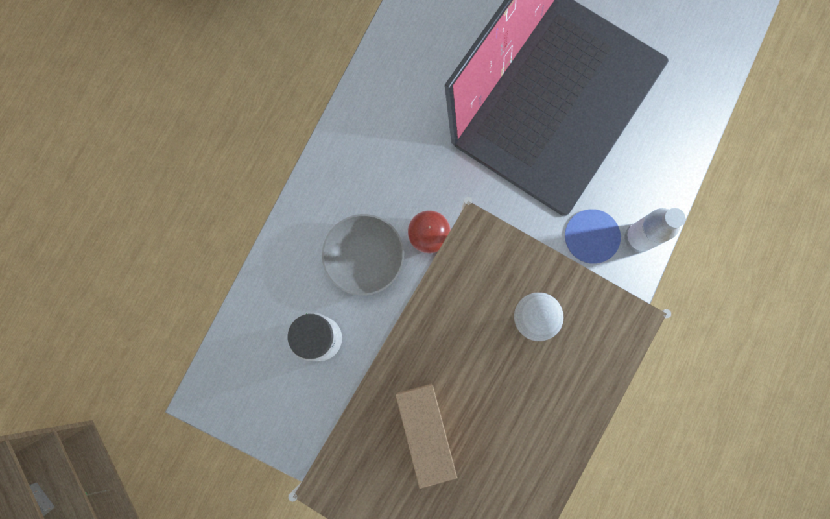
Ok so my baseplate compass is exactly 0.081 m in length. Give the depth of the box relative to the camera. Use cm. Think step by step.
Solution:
Actual span ≈ 10.4 cm
Endpoints: (413, 389), (438, 483)
Span in pixels = √((438 - 413)² + (483 - 389)²) = 97 px
Focal length ≈ 660 px
Distance from the camera = focal length × actual span / span in pixels = 660 × 10.4 / 97 = 70.8 cm
